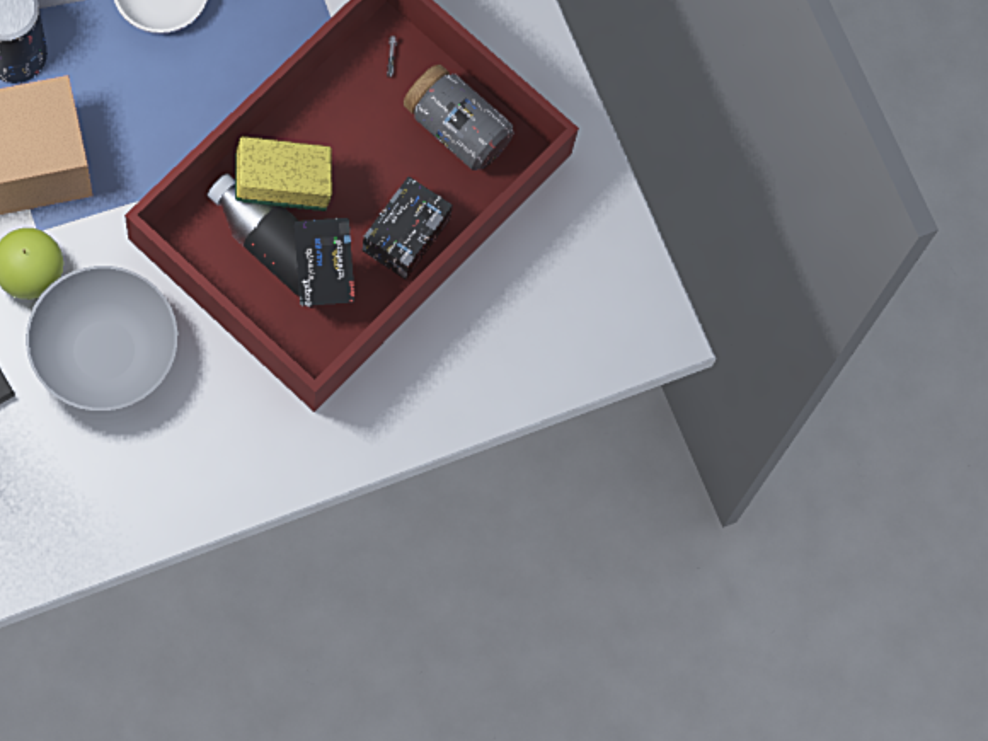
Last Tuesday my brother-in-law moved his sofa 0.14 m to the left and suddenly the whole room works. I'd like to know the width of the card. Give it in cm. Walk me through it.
Distance from the camera ≈ 274.3 cm
Edges: (296, 263), (351, 259)
Apparent size = √((351 − 296)² + (263 − 259)²) = 55 px
Focal length ≈ 2800 px
Physical size = distance from the camera × apparent size ÷ focal length = 274.3 × 55 ÷ 2800 = 5.4 cm
